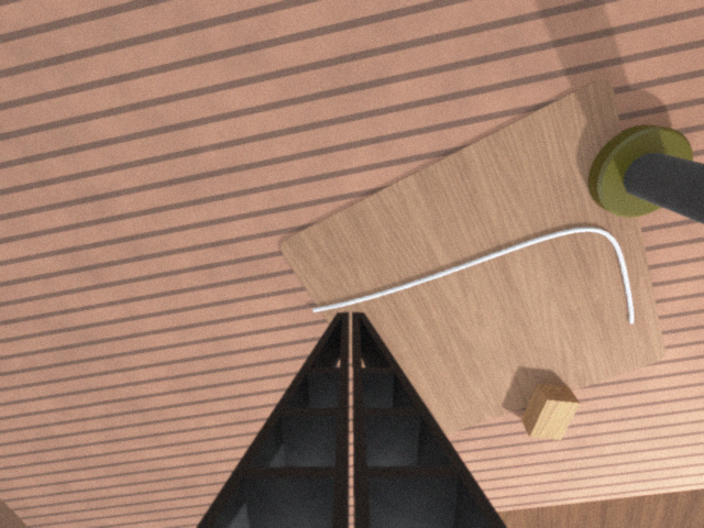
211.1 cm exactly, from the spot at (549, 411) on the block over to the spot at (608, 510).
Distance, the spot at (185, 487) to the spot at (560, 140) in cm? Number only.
90.7
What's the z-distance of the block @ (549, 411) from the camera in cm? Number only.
61
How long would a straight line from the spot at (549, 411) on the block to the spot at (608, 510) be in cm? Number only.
211.1
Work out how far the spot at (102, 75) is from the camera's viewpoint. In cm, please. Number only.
43
